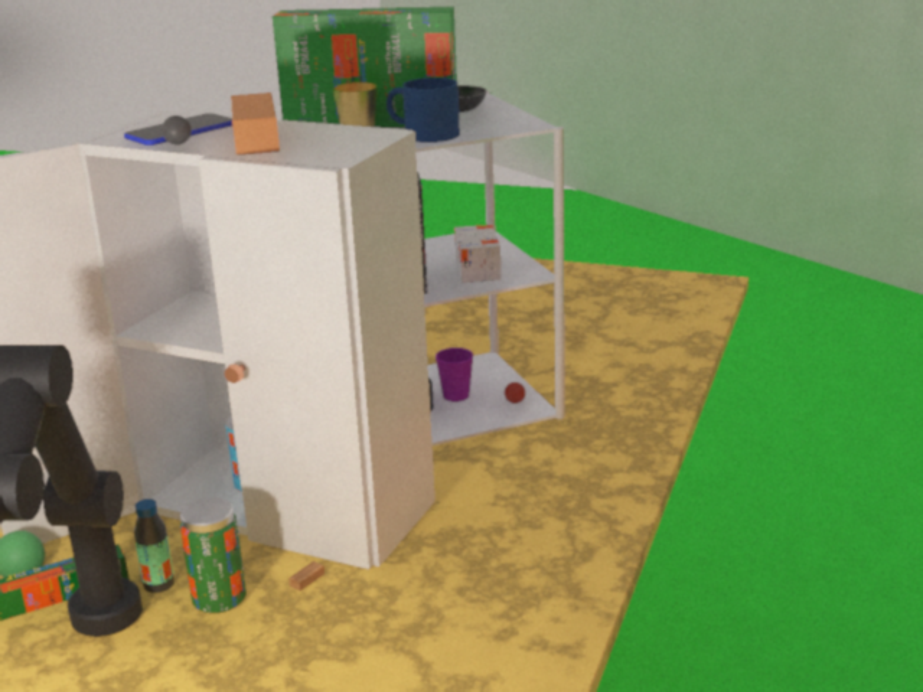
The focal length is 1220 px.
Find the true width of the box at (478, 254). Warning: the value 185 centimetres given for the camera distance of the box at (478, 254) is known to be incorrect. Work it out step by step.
Distance from the camera ≈ 205.4 cm
Edge pixels: (456, 255), (499, 252)
Apparent size = sqrt((499 - 456)^2 + (255 - 252)^2) = 43 px
True size = distance from the camera * apparent size / focal length = 205.4 * 43 / 1220 = 7.2 cm
